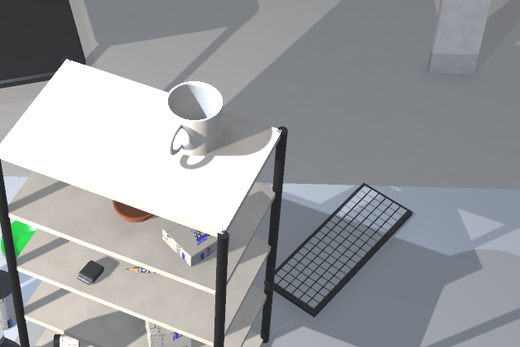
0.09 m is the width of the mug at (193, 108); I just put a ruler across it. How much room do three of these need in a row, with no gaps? Going by the figure you gave, it's 0.27 m.
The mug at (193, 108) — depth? 2.13 m from the camera.
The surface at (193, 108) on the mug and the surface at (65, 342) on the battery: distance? It comes to 0.67 m.
